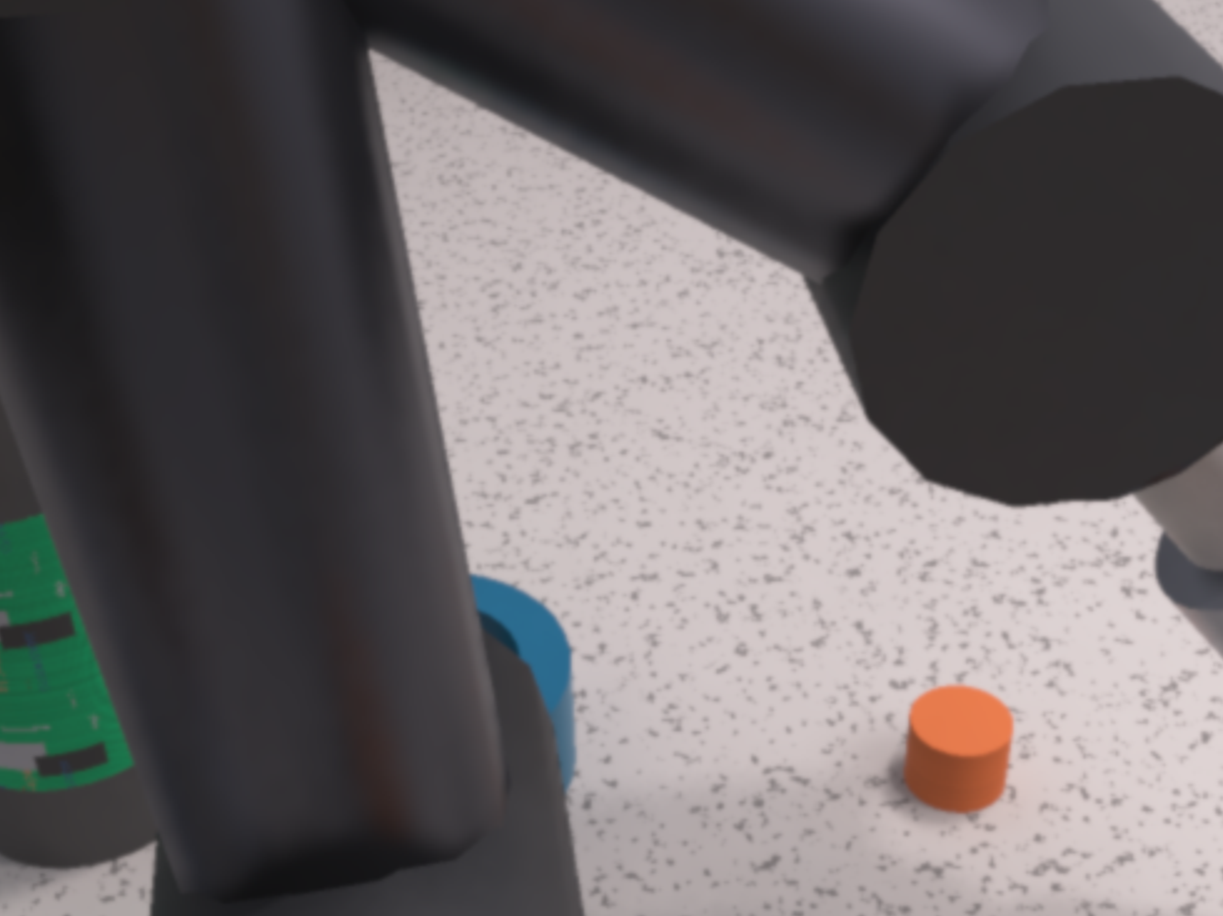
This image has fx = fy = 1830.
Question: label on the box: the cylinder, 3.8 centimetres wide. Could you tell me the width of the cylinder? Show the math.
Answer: Real size ~ 3.8 cm (given)
There's nothing to calculate: the width is 3.8 cm.
